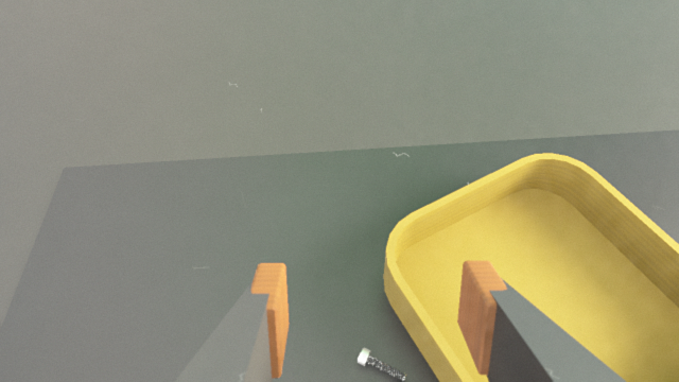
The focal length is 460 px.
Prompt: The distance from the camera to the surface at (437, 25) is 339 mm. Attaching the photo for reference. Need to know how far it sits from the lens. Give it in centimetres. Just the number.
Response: 33.9

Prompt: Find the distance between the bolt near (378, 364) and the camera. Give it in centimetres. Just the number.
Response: 19.4

